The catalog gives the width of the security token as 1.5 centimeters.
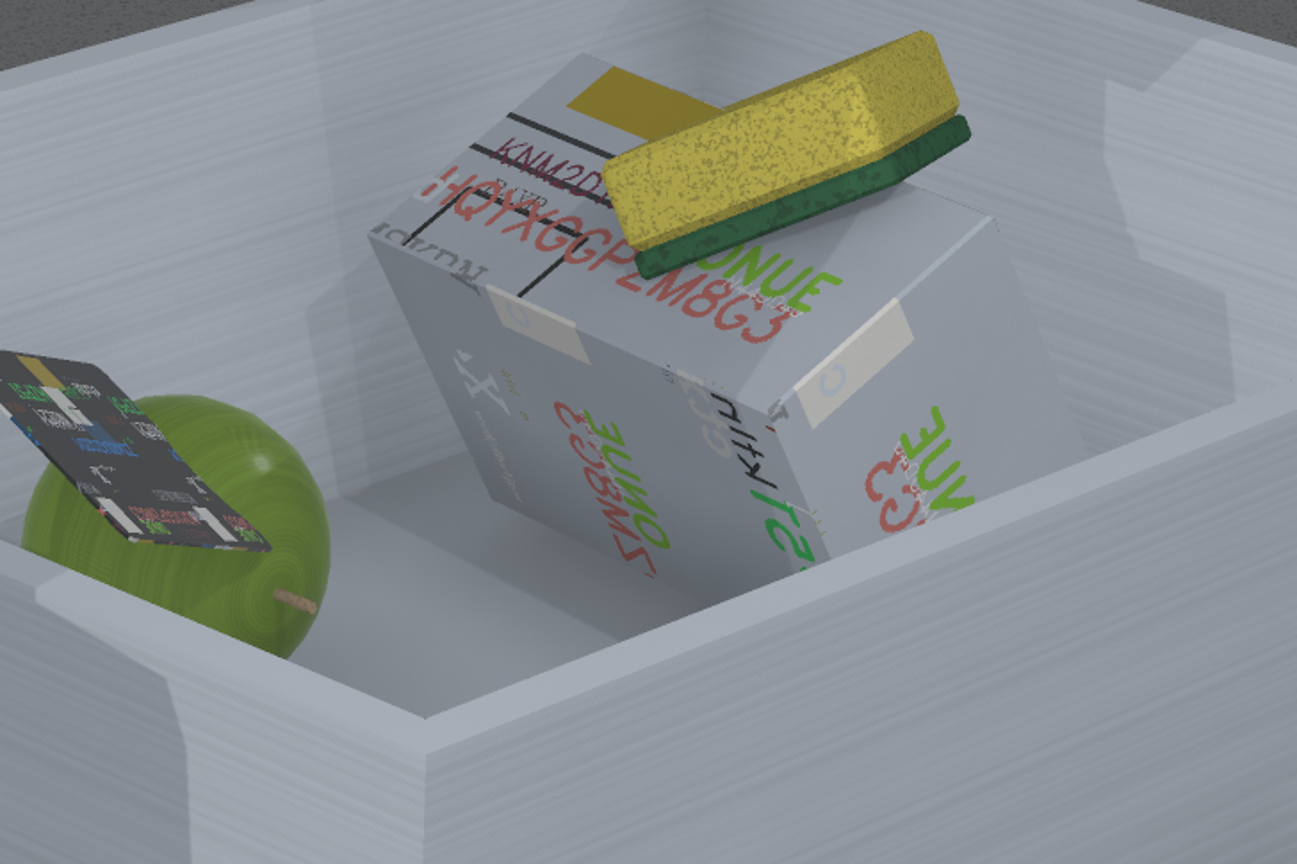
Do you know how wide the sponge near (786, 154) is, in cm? ~3 centimeters.
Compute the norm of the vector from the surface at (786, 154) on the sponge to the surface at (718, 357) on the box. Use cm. ~5 centimeters.
